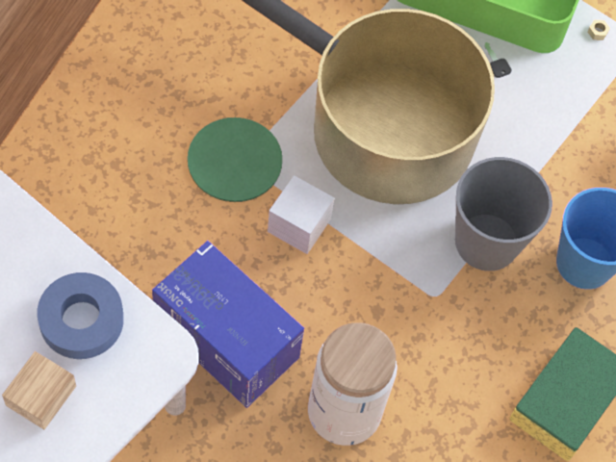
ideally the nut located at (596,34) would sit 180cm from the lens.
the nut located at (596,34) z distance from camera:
151cm
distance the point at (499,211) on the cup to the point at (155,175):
34cm
